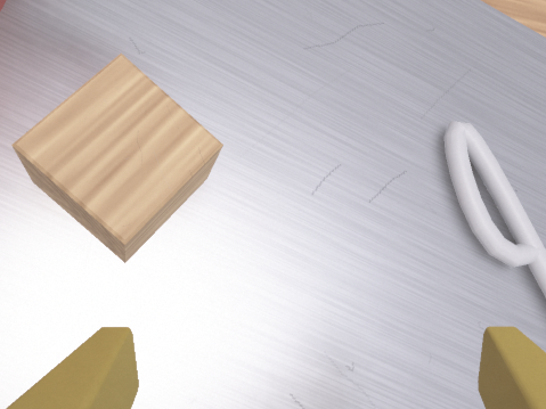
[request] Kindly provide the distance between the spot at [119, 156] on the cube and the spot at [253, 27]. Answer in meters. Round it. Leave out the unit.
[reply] 0.07
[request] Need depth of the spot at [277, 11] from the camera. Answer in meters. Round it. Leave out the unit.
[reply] 0.18
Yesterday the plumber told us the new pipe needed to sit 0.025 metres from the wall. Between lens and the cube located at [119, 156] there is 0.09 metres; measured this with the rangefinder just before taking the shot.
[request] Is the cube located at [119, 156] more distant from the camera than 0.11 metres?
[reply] Nope
